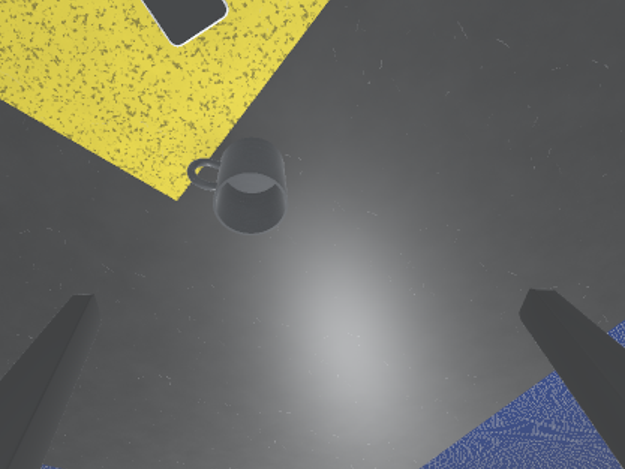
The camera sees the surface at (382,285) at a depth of 66.1 centimeters.
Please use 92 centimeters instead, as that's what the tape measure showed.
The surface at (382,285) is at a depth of 92 centimeters.
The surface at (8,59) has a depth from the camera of 52 centimeters.
